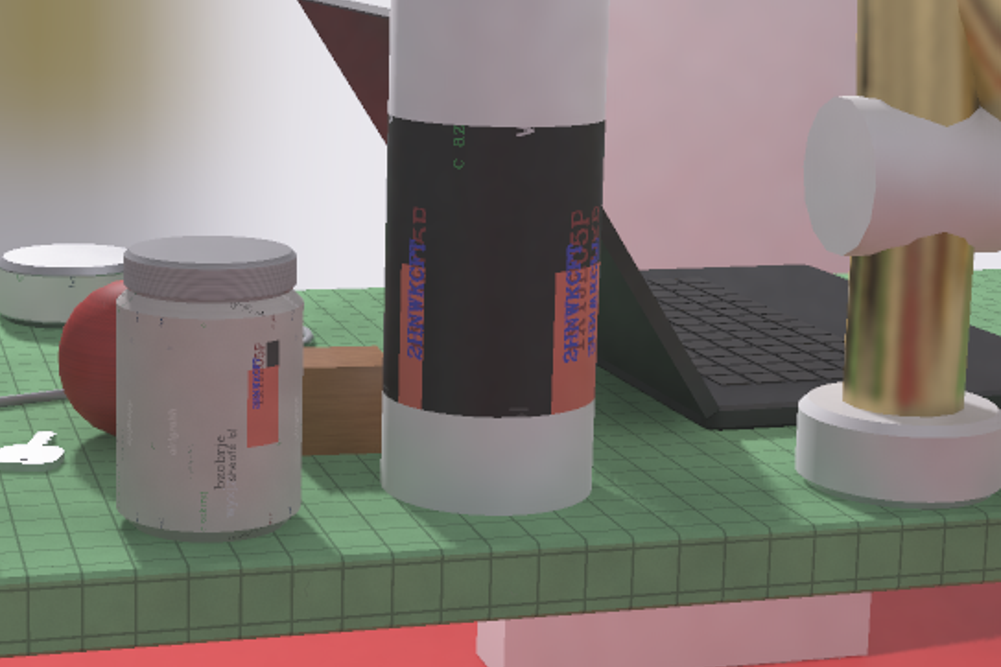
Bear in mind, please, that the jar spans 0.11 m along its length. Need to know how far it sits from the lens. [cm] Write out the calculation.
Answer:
Real span ≈ 11.0 cm (from the question)
Edge pixels: (210, 236), (210, 542)
Apparent span = 542 - 236 = 306 px
Focal length ≈ 2040 px
Depth = focal length · real span / apparent span = 2040 · 11.0 / 306 = 73.3 cm
